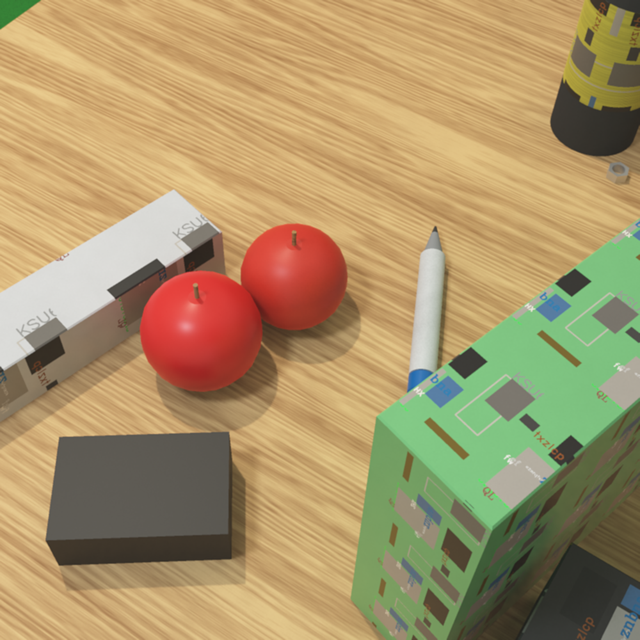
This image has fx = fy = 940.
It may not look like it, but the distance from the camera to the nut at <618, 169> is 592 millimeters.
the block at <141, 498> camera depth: 422 millimeters
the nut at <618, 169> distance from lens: 592 millimeters
